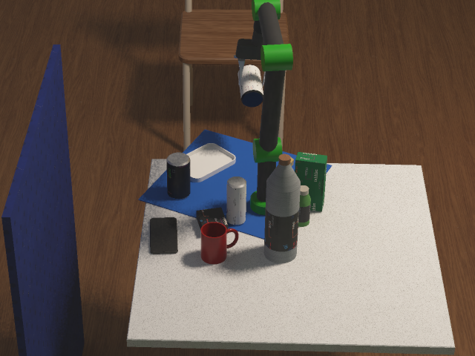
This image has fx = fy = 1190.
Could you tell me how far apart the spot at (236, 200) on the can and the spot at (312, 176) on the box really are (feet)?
0.7 feet
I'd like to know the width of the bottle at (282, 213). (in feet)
0.3 feet
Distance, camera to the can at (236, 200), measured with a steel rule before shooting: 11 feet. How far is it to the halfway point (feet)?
5.5 feet
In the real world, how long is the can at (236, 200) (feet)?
0.5 feet
